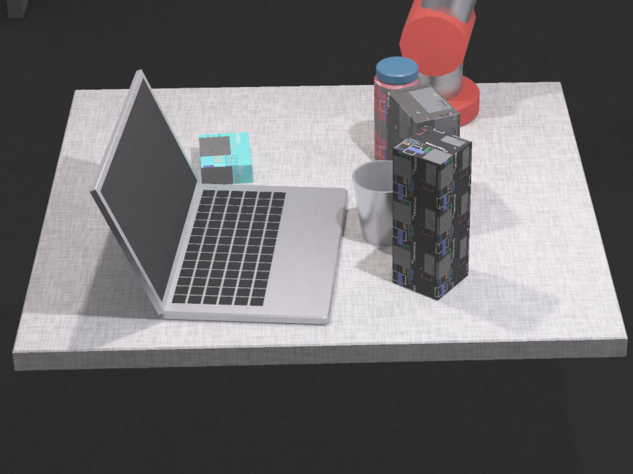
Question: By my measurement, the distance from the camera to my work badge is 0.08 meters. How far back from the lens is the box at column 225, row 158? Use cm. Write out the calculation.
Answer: True span: about 6.9 cm
Opposite edges: (200, 160), (250, 157)
Apparent span = sqrt((250 - 200)^2 + (160 - 157)^2) = 50 px
Focal length: about 1770 px
Distance from the camera = focal length * true span / apparent span = 1770 * 6.9 / 50 = 244.3 cm
